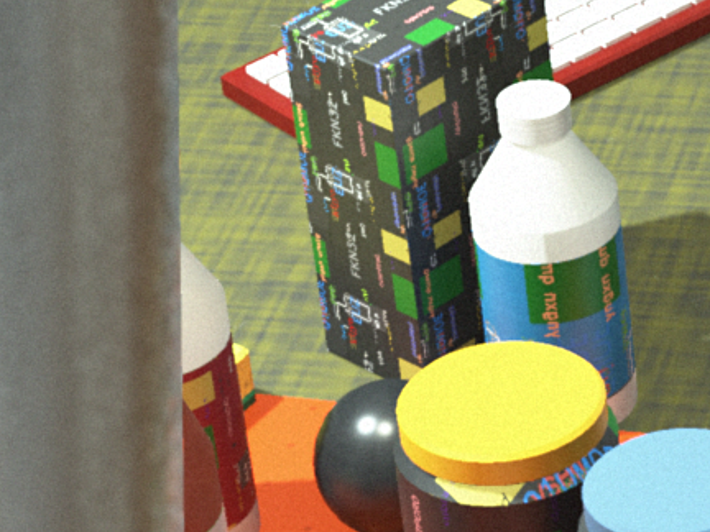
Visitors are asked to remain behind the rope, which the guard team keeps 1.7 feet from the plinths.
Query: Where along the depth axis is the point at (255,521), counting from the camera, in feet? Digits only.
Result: 6.1
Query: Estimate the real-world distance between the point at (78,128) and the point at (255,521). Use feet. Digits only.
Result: 1.9
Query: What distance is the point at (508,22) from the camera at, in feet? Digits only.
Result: 6.2
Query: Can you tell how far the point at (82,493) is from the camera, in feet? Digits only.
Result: 4.4
